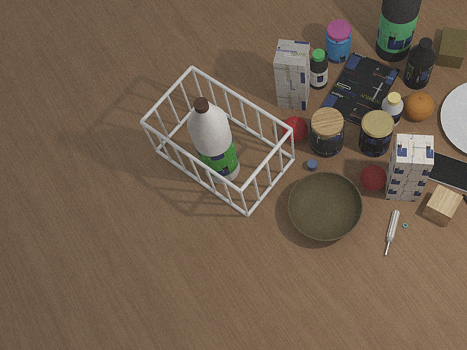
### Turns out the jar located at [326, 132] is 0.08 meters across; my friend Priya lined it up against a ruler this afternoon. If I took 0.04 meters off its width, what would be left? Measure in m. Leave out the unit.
0.04

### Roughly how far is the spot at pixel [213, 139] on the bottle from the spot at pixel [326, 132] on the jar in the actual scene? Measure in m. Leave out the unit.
0.28

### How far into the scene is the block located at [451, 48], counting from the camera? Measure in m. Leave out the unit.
1.5

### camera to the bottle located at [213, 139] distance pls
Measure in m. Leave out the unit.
1.27

